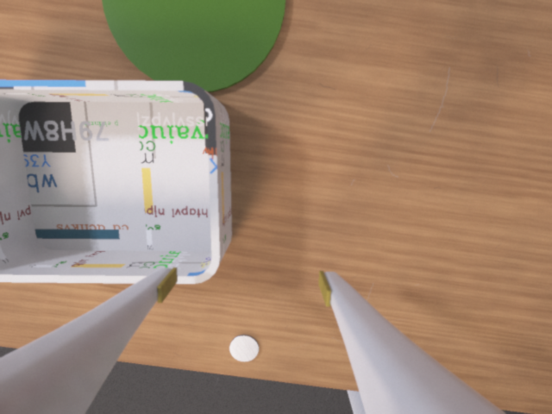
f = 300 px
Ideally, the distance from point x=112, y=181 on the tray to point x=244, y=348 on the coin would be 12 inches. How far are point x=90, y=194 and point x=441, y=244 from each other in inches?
The distance is about 9 inches.
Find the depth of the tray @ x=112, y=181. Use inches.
8 inches, roughly.
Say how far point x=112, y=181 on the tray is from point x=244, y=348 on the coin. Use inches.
Somewhere around 6 inches.
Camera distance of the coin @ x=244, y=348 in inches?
The depth is 8 inches.
